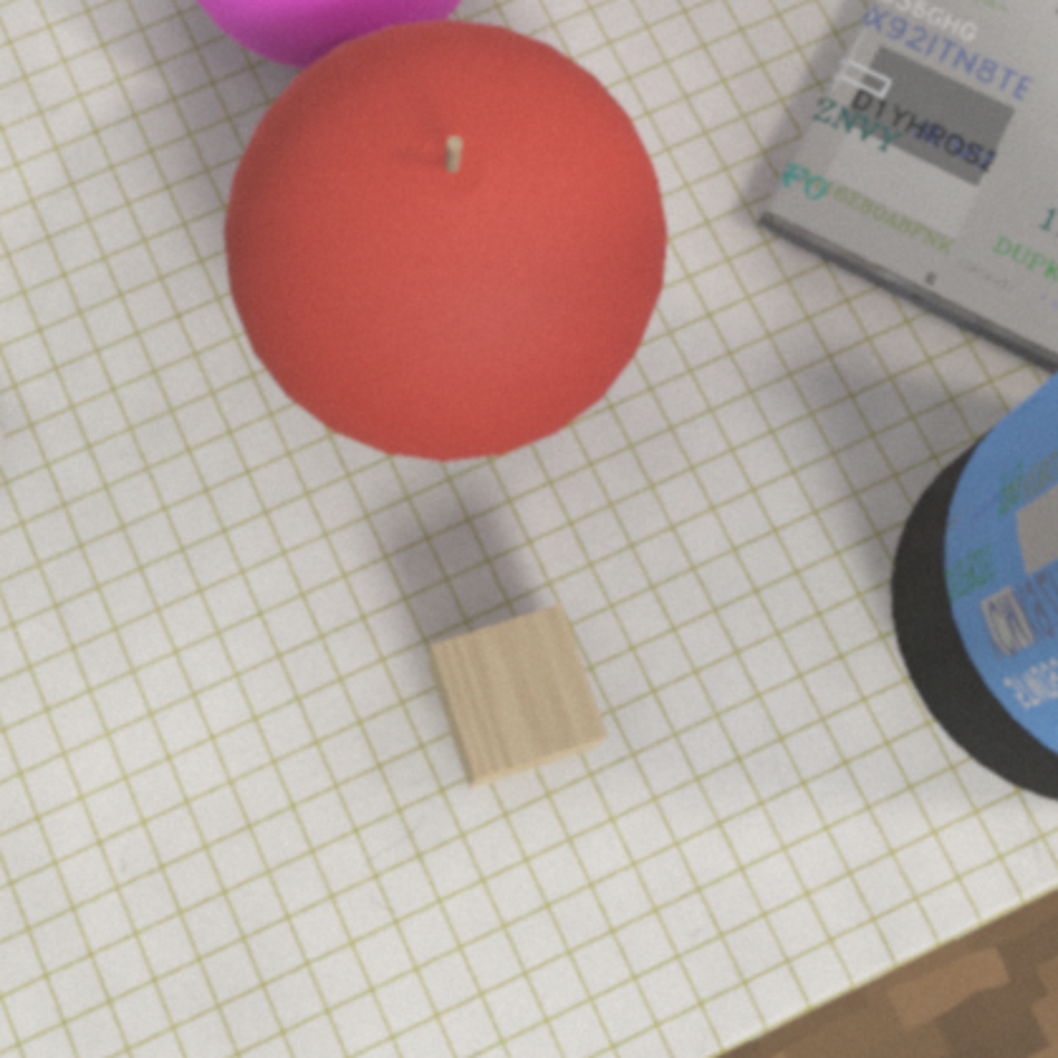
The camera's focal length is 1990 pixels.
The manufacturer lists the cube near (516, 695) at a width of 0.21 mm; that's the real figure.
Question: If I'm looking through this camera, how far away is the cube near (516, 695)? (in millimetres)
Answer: 365 mm

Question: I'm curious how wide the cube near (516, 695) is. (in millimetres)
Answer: That 0.21 mm doesn't fit this picture. I'd estimate 26 mm.

